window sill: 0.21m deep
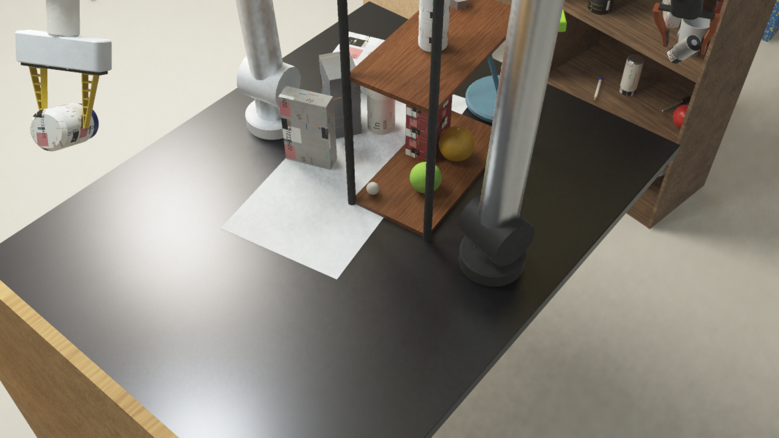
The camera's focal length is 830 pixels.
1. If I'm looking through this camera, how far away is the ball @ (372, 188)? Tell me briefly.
It's 1.66m away.
